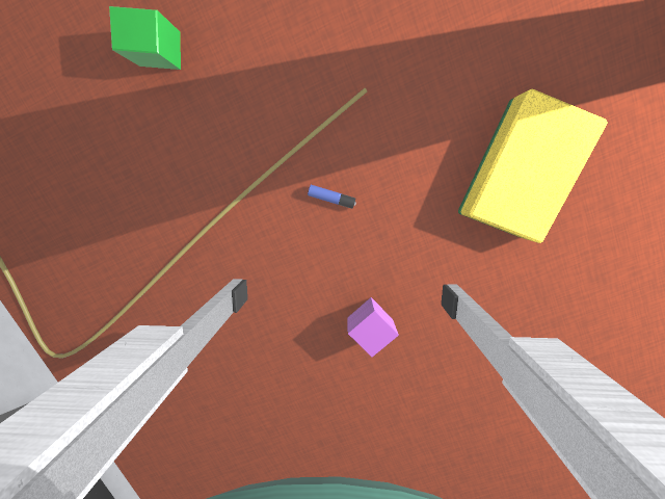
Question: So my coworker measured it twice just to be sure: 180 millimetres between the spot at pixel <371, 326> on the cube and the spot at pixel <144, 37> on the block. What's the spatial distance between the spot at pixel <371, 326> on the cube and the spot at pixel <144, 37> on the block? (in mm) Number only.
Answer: 180

